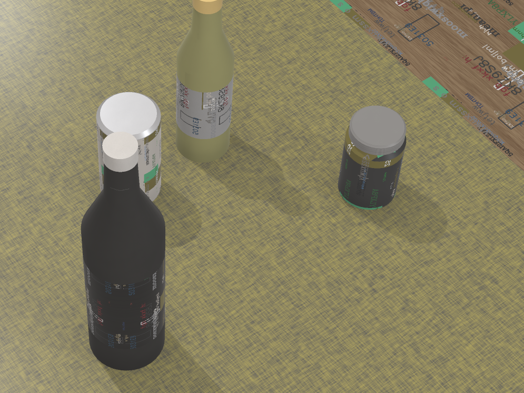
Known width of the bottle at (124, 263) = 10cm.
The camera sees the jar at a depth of 198cm.
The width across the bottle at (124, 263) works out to 10cm.
